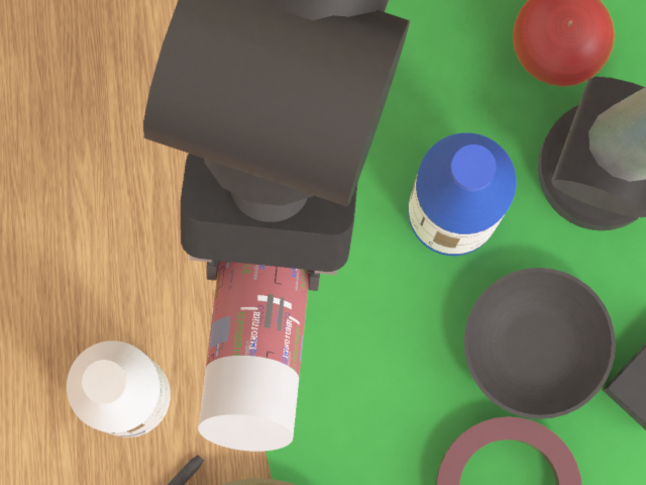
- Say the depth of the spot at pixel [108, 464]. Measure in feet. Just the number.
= 5.2
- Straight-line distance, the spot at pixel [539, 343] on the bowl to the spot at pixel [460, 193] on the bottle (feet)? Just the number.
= 0.7
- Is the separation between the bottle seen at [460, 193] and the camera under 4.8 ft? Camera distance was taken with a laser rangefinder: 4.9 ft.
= Nope
